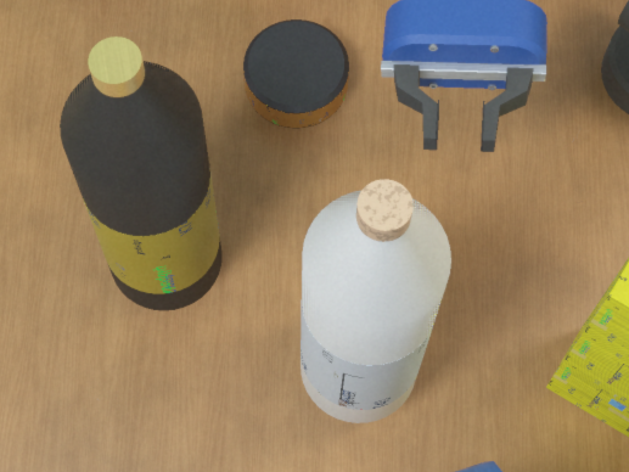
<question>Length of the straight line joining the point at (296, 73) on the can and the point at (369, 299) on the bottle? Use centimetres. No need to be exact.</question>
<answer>34cm</answer>
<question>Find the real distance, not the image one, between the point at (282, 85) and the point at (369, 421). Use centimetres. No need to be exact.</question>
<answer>27cm</answer>
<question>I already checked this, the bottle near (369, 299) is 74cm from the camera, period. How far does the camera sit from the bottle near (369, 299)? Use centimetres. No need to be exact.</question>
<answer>74cm</answer>
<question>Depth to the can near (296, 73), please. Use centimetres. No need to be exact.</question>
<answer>104cm</answer>
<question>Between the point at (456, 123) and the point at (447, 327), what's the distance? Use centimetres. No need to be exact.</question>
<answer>17cm</answer>
